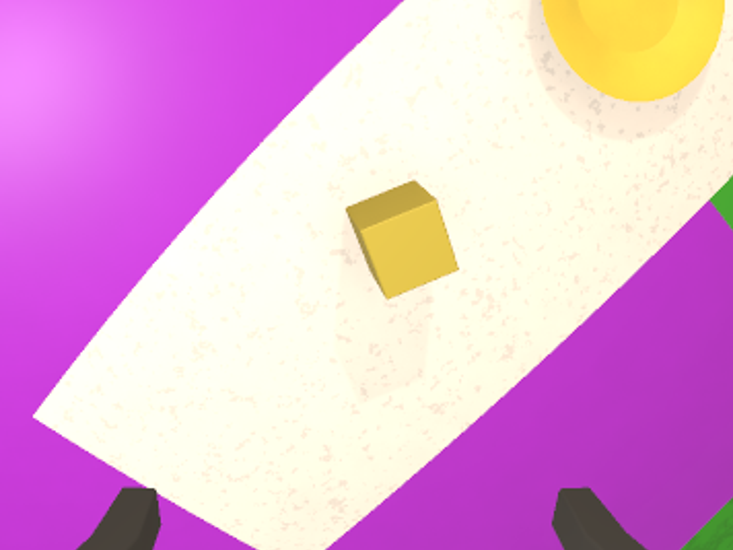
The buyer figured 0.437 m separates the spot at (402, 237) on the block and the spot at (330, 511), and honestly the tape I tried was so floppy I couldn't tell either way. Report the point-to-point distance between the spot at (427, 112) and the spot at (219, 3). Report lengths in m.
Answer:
The straight-line distance between the spot at (427, 112) and the spot at (219, 3) is 0.141 m.
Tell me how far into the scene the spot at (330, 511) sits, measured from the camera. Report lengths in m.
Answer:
Seen from the camera, the spot at (330, 511) lies at a depth of 0.512 m.
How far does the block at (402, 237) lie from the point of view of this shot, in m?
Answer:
The camera sees the block at (402, 237) at a depth of 0.382 m.
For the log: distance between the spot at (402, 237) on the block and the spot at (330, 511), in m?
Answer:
Measured point to point, the spot at (402, 237) on the block and the spot at (330, 511) are 0.254 m apart.
